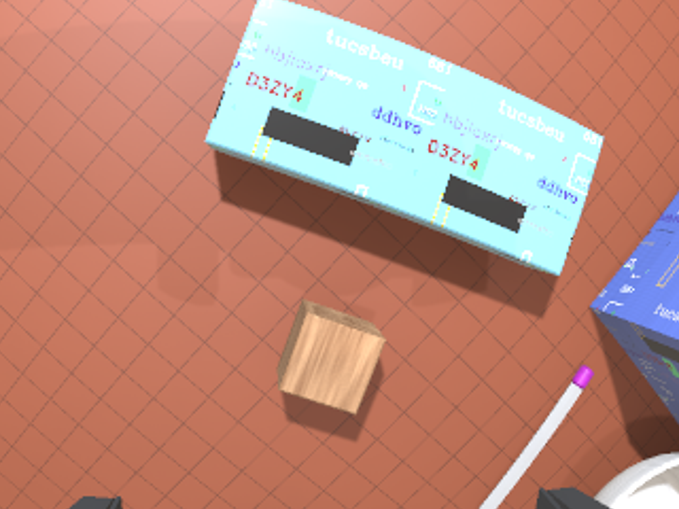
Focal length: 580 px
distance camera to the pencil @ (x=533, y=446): 23 cm
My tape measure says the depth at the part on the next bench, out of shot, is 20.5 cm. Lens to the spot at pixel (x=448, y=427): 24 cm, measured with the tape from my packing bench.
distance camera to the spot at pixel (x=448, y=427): 24 cm
